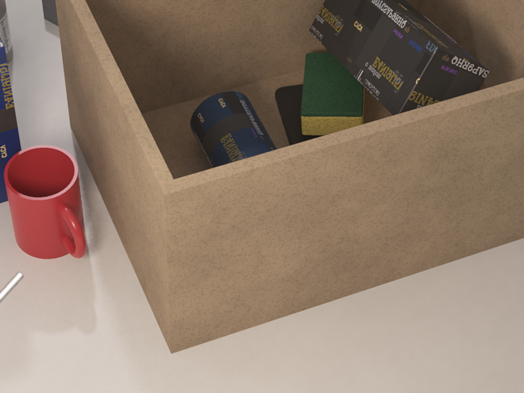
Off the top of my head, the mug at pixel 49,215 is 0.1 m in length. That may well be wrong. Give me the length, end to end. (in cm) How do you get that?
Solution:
Depth ≈ 125.3 cm
Endpoints: (37, 145), (51, 258)
Size in pixels = √((51 − 37)² + (258 − 145)²) = 114 px
Focal length ≈ 1340 px
Real size = depth × size in pixels / focal length = 125.3 × 114 / 1340 = 10.7 cm
